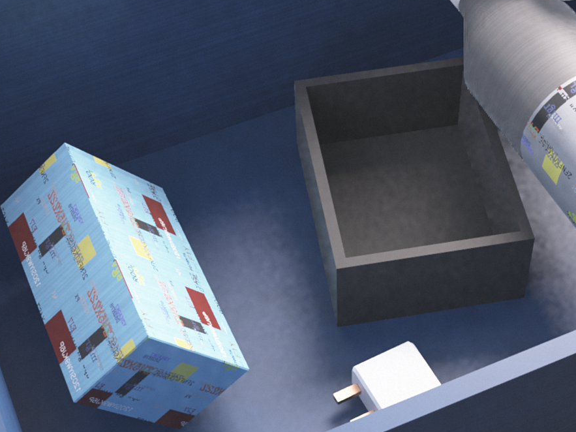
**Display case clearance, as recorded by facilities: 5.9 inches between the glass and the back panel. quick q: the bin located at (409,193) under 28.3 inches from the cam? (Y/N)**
N

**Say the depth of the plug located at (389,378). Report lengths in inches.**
About 32.4 inches

